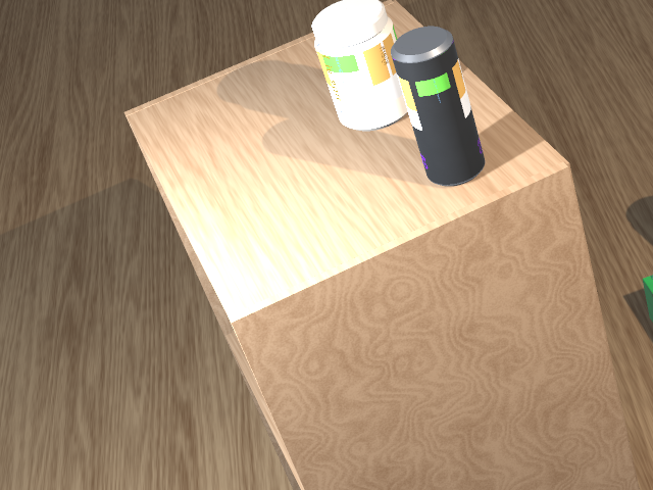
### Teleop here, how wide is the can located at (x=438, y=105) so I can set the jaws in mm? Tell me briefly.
The width across the can located at (x=438, y=105) works out to 51 millimetres.

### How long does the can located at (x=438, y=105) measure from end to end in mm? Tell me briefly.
The true length of the can located at (x=438, y=105), not its pixel size, is 139 millimetres.

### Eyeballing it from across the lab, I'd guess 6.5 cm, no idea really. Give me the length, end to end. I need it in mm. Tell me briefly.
The span of the can located at (x=438, y=105) along its longest direction is 139 millimetres.

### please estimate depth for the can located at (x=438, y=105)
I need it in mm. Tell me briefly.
The can located at (x=438, y=105) sits 1109 millimetres from the camera.

